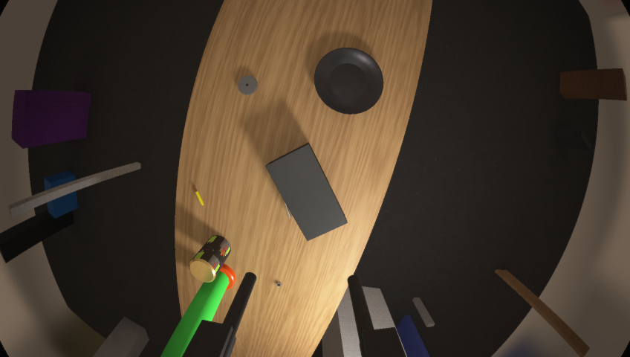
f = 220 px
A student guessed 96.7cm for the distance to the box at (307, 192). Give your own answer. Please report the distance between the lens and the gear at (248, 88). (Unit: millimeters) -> 431
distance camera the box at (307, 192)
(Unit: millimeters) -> 443
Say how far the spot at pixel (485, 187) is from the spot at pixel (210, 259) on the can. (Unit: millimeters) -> 2006
